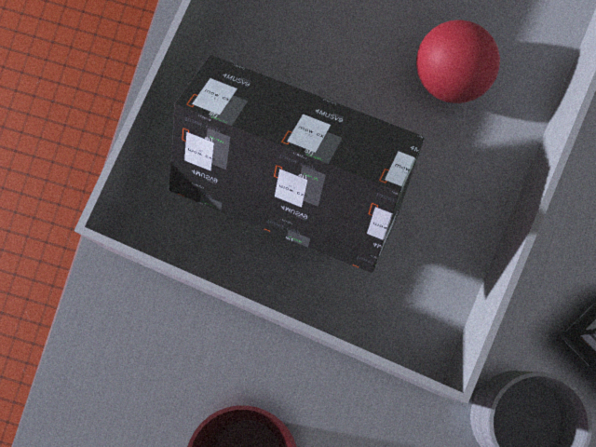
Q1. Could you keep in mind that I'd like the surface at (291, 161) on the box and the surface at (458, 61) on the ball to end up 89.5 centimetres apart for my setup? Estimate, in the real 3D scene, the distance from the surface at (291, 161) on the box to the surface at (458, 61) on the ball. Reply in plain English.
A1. Close to 18.2 centimetres.

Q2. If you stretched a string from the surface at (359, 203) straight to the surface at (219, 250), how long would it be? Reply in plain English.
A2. I get 17.9 centimetres.

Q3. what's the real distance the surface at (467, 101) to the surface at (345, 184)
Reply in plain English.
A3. That's roughly 18 centimetres.

